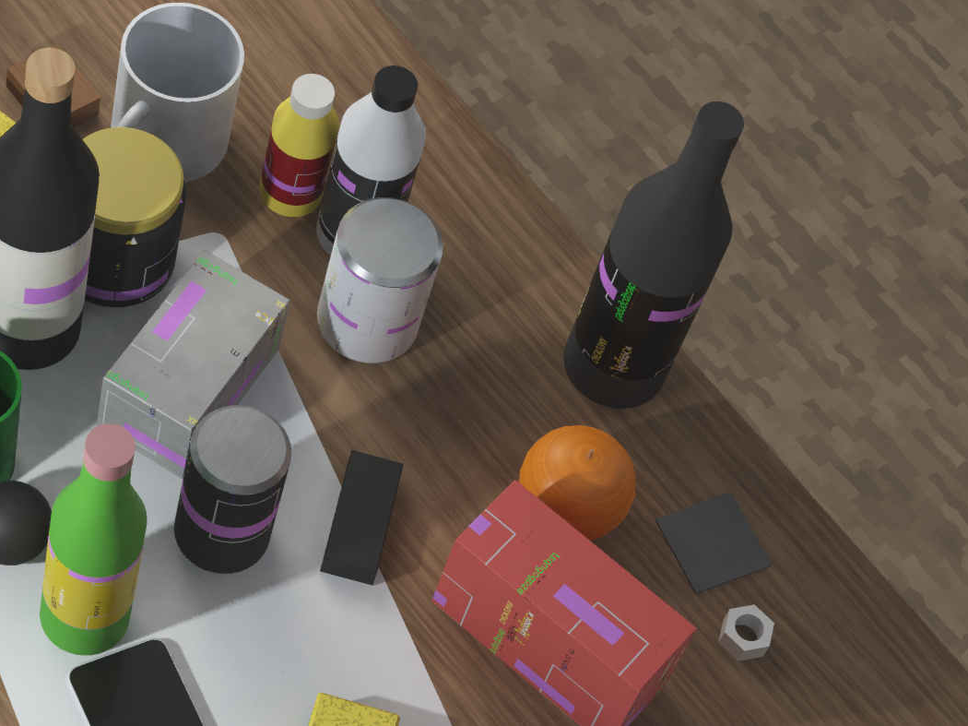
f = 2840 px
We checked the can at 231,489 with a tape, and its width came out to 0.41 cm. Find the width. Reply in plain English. Roughly 6 cm. The 0.41 cm figure must have the wrong number or unit.
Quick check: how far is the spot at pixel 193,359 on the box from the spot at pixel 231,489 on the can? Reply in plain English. Around 14 cm.
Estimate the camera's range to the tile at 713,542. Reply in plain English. Roughly 199 cm from the viewpoint.
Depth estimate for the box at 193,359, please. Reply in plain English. 192 cm or so.
